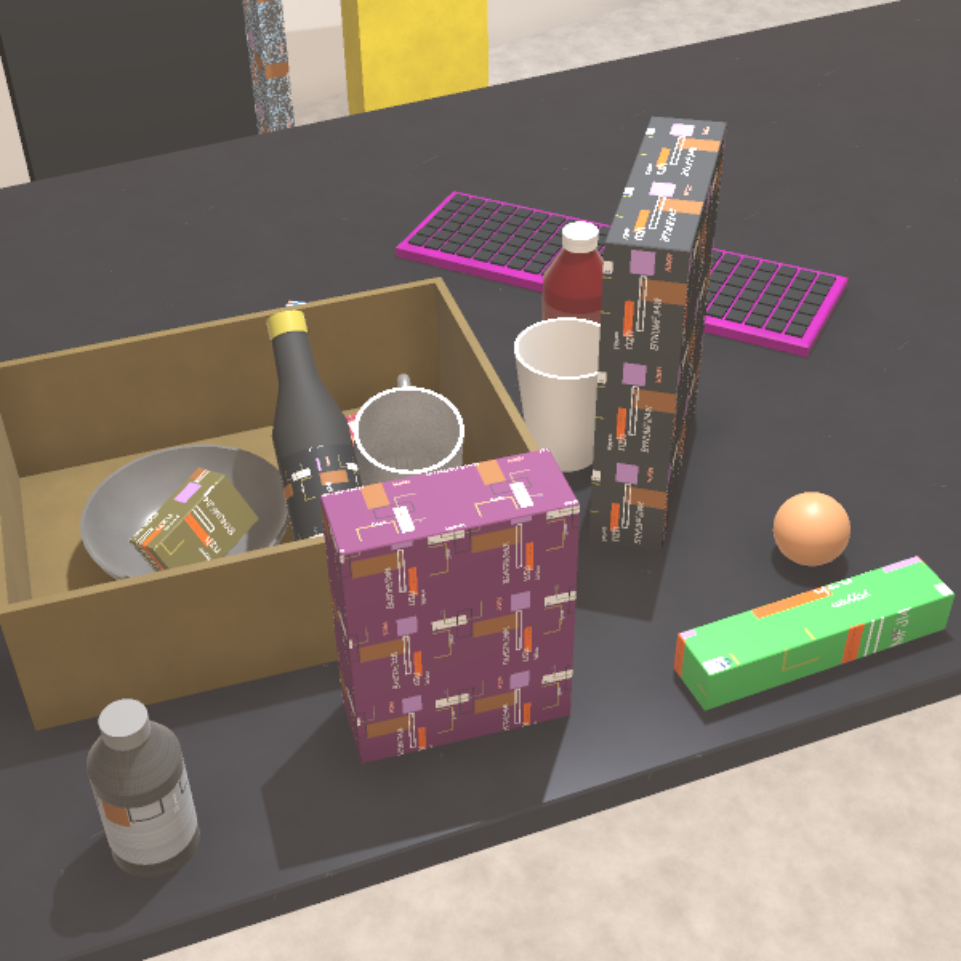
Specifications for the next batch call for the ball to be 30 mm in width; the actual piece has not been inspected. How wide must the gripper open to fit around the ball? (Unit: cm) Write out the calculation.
Distance ~ 106.7 cm
Endpoints: (774, 528), (849, 528)
Size in the image = 849 - 774 = 75 px
Focal length ~ 1410 px
True size = distance * size in the image / focal length = 106.7 * 75 / 1410 = 5.7 cm
